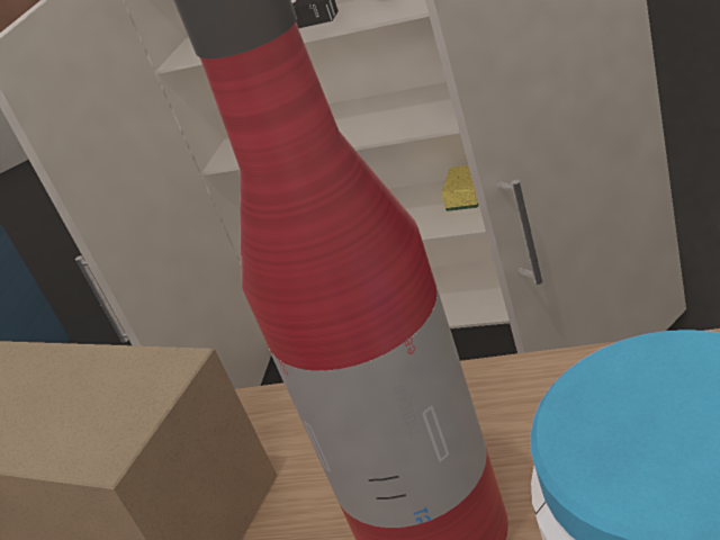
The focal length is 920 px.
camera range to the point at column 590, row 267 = 135.7 cm
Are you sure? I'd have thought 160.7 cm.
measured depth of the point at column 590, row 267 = 135.7 cm
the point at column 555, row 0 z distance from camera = 116 cm
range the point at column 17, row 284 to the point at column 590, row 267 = 123.1 cm
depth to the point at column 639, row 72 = 132 cm
